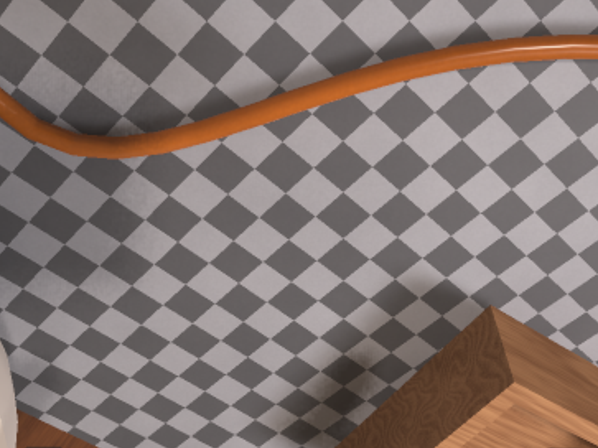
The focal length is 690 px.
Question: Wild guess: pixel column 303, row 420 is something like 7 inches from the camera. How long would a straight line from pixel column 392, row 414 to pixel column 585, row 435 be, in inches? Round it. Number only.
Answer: 2

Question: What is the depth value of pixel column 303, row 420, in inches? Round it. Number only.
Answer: 9

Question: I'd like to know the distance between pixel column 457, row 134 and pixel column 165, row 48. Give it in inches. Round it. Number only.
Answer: 3

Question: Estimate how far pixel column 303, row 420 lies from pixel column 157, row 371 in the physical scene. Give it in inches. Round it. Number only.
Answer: 2

